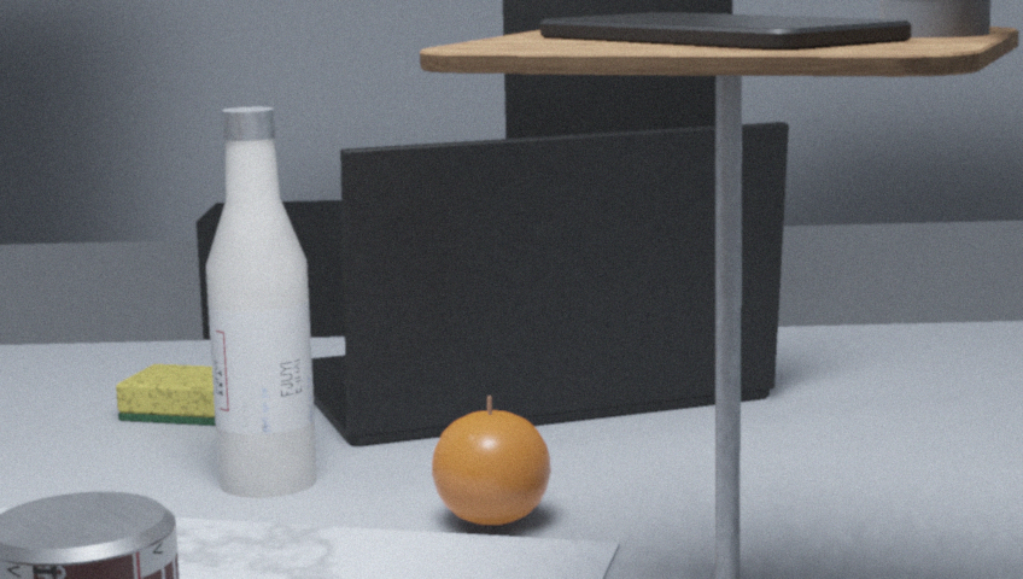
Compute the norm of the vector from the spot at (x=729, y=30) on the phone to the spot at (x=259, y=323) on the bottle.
About 0.439 m apart.

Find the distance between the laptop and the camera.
About 1.127 m.

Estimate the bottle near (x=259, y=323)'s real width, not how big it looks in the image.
Maybe 0.058 m.

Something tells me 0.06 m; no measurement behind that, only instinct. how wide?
About 0.058 m across.

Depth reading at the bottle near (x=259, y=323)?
1 m or so.

